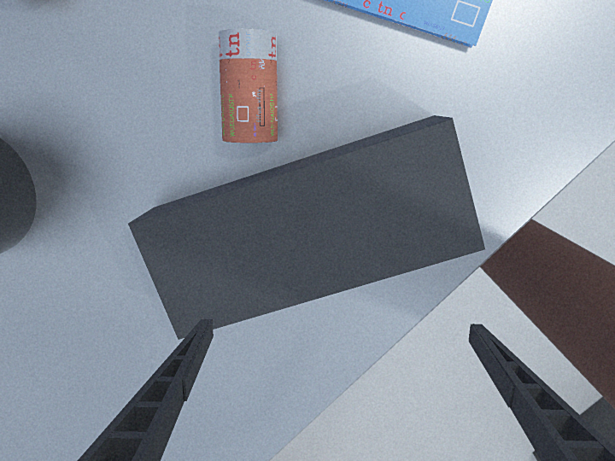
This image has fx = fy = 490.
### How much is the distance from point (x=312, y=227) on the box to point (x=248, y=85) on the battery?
Straight line: 86 mm.

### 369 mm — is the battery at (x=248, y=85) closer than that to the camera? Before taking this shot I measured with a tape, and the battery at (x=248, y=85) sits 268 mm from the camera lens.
yep

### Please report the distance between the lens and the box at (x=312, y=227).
It's 274 mm away.

